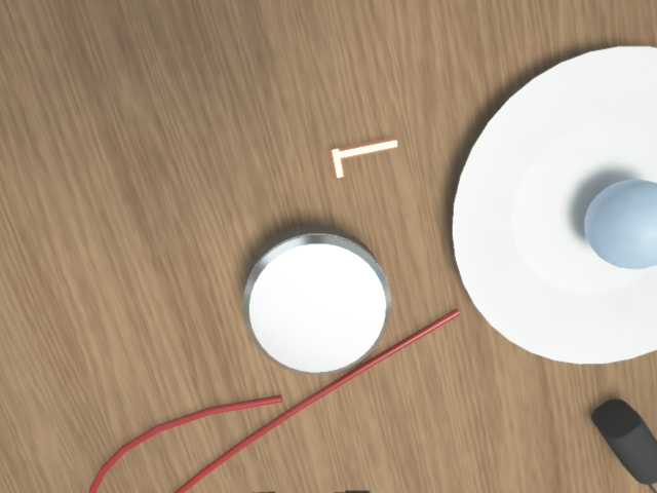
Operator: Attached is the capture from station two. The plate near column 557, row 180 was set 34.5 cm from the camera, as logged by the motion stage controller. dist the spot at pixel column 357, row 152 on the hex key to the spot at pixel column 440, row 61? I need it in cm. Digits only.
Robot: 7
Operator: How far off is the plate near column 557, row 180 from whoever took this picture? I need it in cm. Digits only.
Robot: 34.5
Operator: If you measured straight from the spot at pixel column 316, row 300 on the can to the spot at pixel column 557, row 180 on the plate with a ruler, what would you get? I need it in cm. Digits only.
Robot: 16.2
